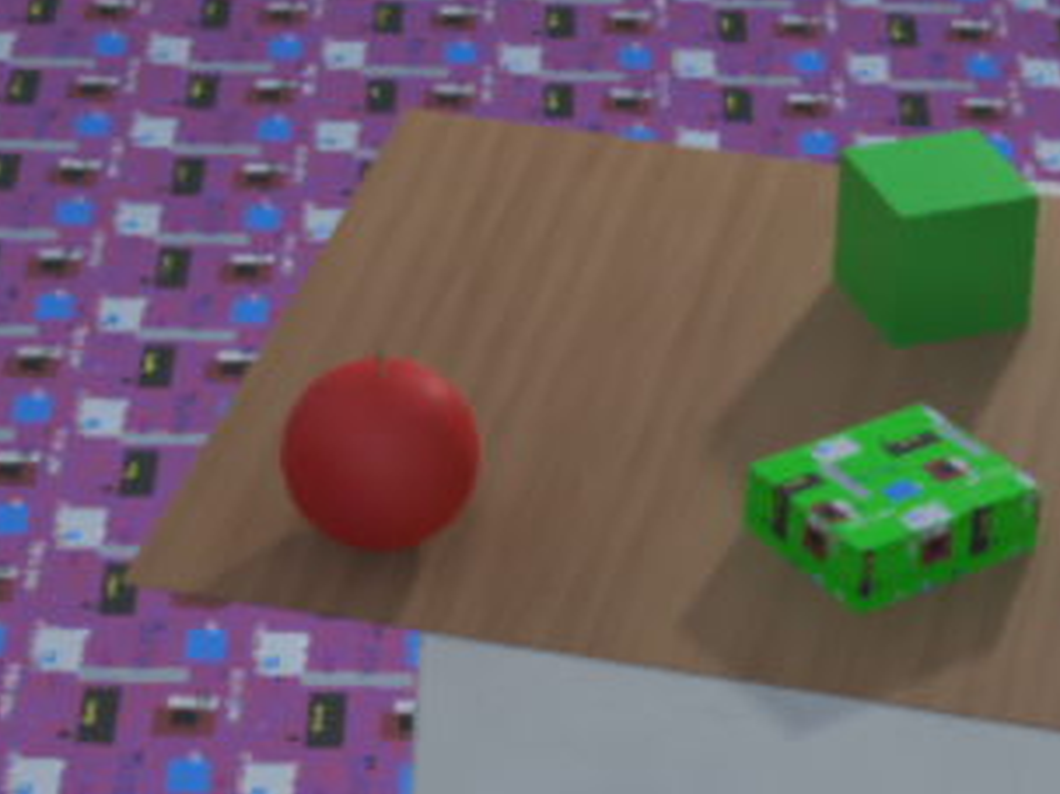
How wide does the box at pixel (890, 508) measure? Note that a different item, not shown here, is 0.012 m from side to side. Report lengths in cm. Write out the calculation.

Depth ≈ 160.7 cm
Endpoints: (774, 550), (1011, 466)
Apparent size = √((1011 − 774)² + (550 − 466)²) = 251 px
Focal length ≈ 4410 px
True size = depth × apparent size / focal length = 160.7 × 251 / 4410 = 9.1 cm
